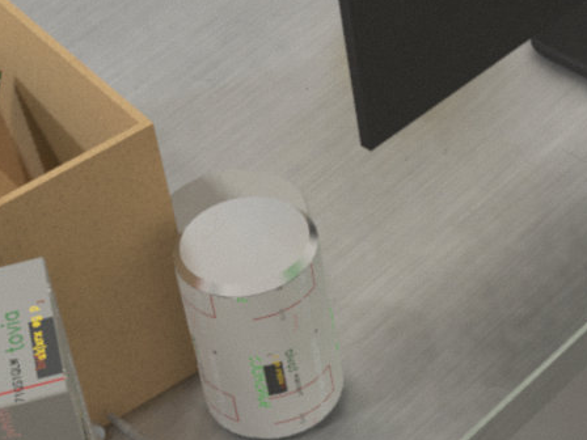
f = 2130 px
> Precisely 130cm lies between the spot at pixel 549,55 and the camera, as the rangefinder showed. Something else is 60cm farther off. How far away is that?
Going by the figure you gave, it's 190cm.
